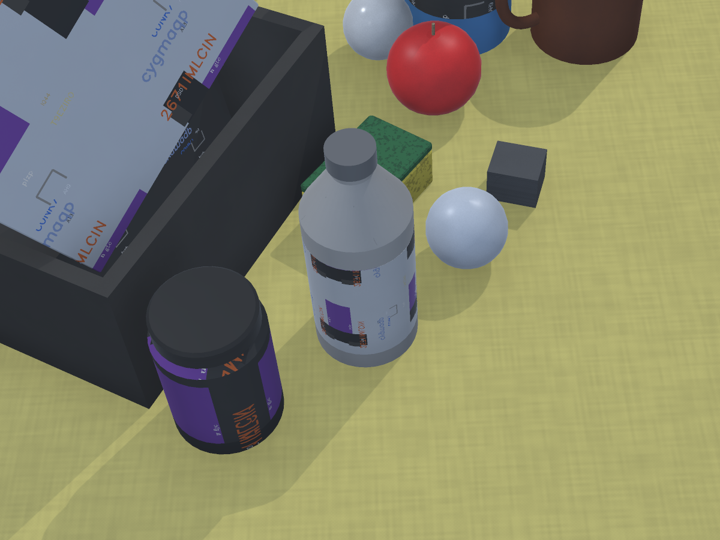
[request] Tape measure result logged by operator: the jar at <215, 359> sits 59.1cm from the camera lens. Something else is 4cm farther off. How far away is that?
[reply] 63.1cm
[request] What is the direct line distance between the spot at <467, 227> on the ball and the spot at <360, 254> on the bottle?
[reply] 10.7cm
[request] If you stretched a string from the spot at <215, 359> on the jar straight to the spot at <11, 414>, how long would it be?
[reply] 16.7cm
